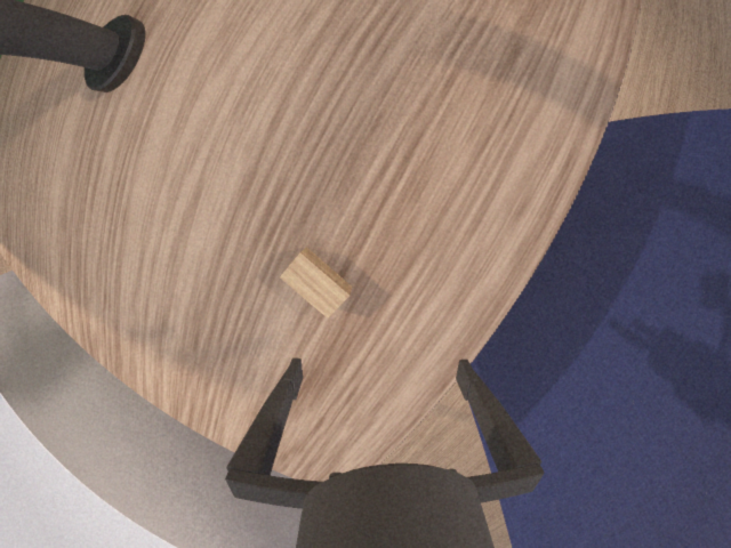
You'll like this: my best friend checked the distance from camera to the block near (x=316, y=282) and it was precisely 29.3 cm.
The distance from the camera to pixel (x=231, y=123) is 26.9 cm.
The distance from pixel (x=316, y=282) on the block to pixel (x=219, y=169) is 16.6 cm.
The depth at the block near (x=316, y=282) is 29.3 cm.
